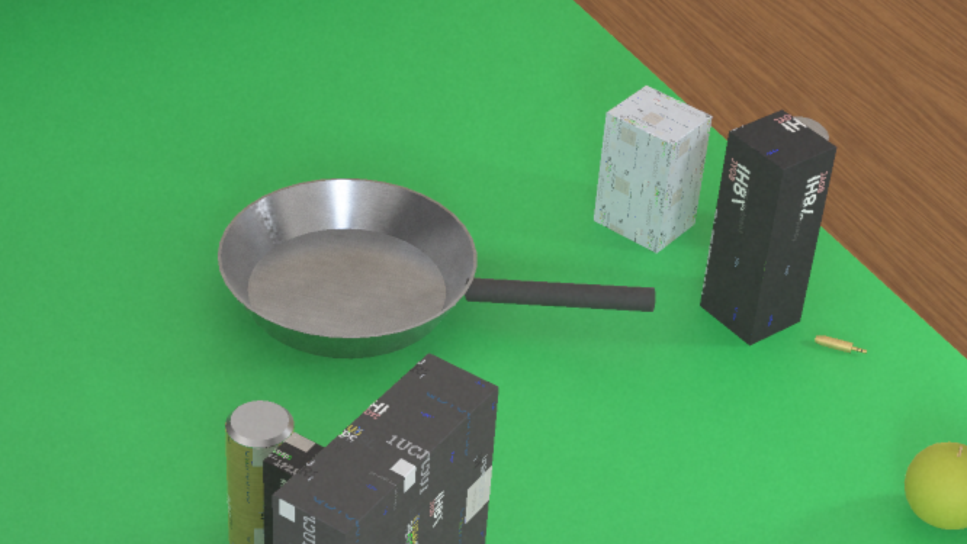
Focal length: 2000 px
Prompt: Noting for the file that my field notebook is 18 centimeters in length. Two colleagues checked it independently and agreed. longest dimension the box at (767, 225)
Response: 21 centimeters

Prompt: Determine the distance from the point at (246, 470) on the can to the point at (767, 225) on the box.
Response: 53 centimeters

